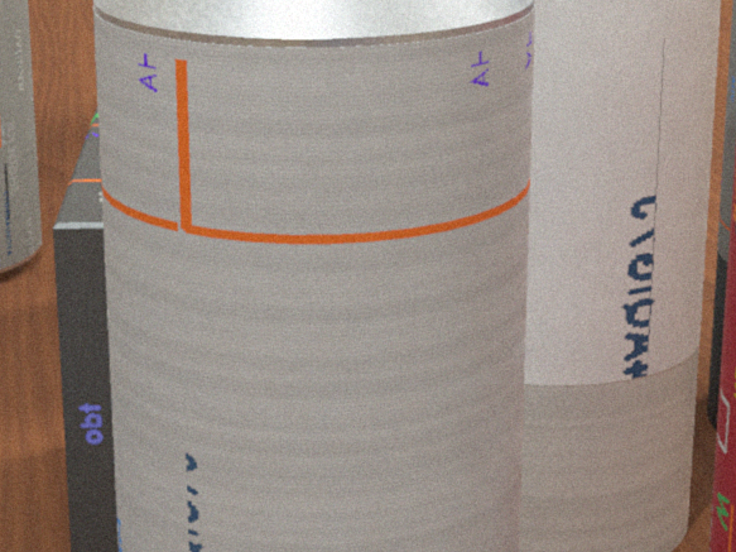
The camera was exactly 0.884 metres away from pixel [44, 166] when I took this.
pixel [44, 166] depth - 0.884 metres
